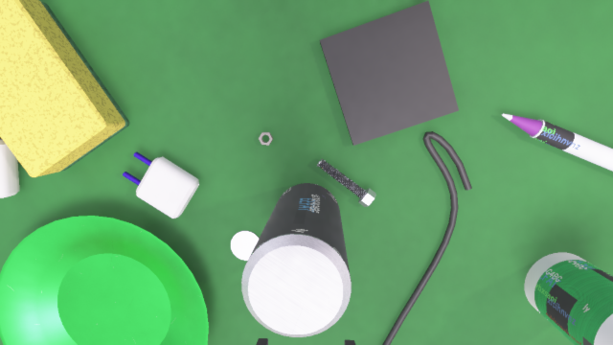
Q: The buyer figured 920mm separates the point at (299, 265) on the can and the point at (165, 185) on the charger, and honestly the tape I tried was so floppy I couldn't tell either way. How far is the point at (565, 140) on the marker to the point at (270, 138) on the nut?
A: 220mm.
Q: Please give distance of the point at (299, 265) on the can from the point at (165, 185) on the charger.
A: 164mm.
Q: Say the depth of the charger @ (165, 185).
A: 293mm.
